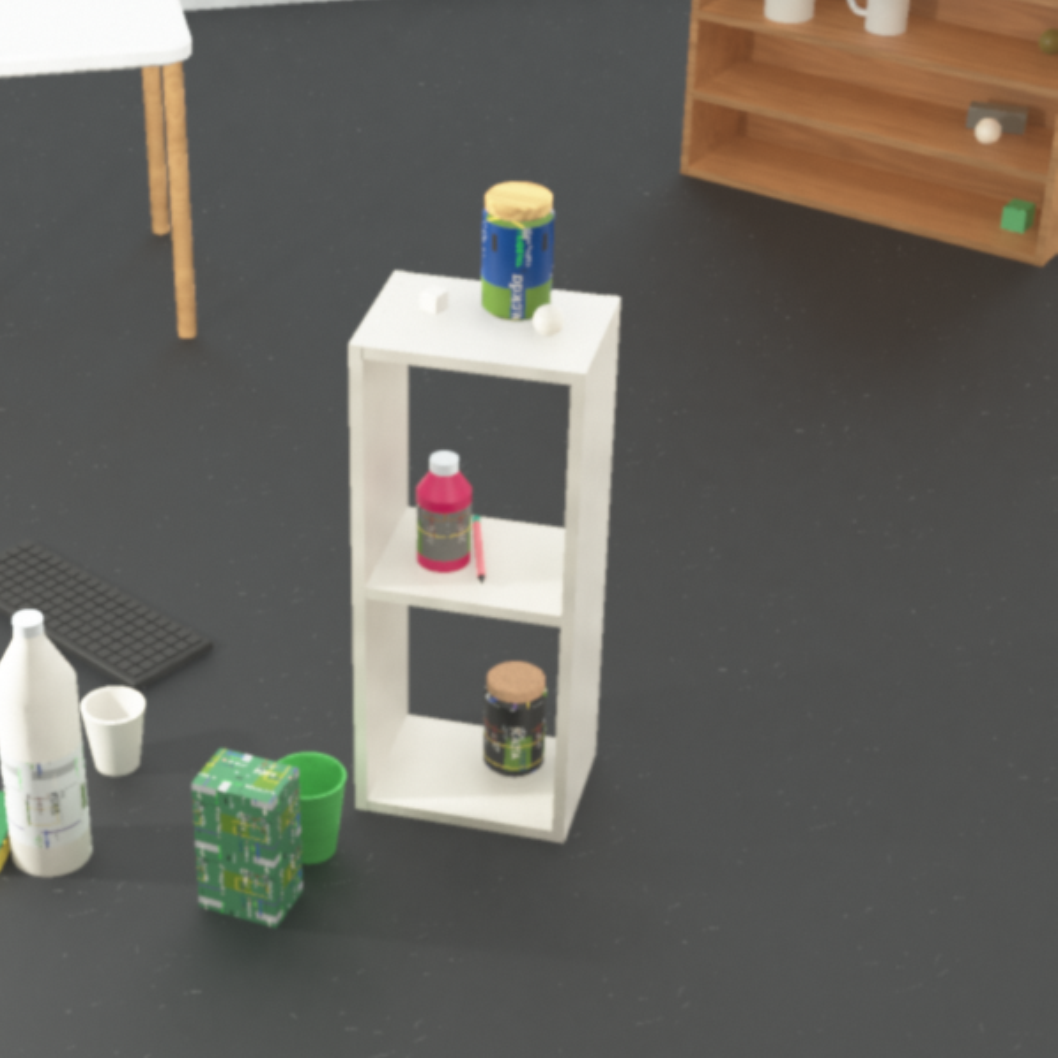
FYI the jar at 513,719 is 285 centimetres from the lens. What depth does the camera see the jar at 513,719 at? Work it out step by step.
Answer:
Distance = 285.0 cm (from the question)
There's nothing to calculate: the depth is 285.0 cm.
